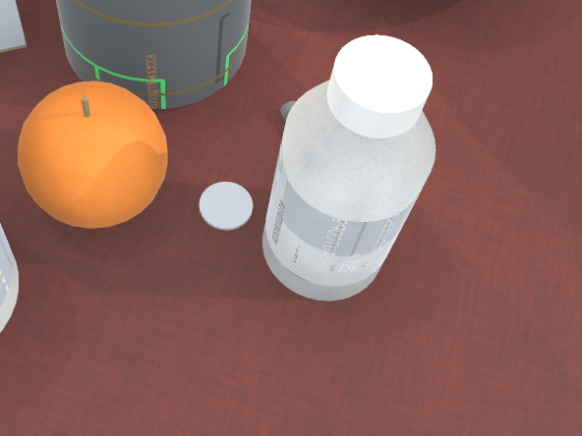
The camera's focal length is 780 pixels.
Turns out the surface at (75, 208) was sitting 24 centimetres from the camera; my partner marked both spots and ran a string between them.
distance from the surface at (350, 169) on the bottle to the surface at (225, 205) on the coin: 8.3 centimetres
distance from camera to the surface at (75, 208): 24 centimetres
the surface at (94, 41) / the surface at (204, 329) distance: 10.5 centimetres
